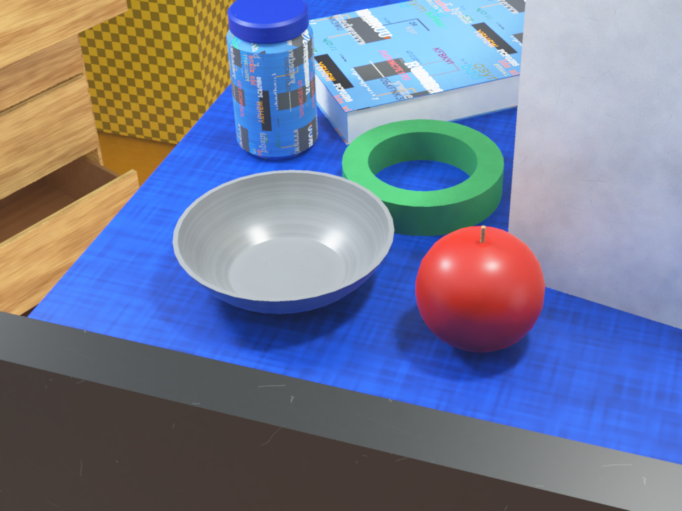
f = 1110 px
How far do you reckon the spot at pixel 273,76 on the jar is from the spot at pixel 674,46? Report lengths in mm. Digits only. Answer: 301
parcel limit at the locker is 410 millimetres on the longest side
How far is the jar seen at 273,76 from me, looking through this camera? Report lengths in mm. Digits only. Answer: 774
